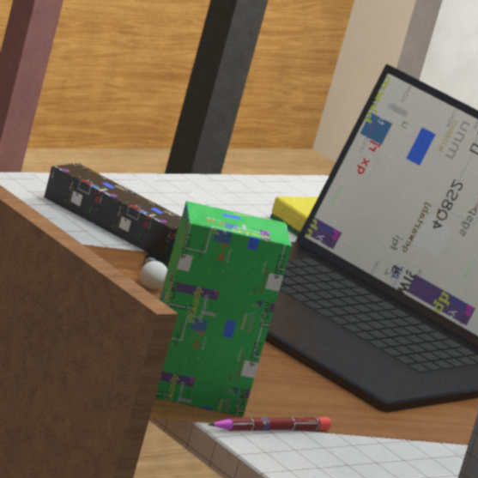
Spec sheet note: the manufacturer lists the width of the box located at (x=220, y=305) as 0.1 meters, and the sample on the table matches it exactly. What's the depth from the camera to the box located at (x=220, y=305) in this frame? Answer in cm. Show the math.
Physical size = 10.0 cm (your figure)
Edge pixels: (160, 294), (269, 323)
Size in the image = sqrt((269 - 160)**2 + (323 - 294)**2) = 113 px
Focal length ~ 2780 px
Depth = focal length * physical size / size in the image = 2780 * 10.0 / 113 = 246.0 cm
